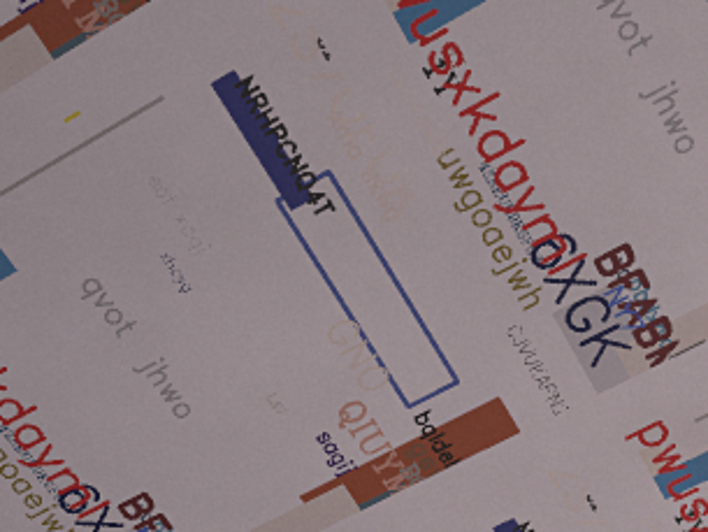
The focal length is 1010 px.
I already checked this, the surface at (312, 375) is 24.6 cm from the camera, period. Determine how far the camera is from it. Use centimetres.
24.6 cm
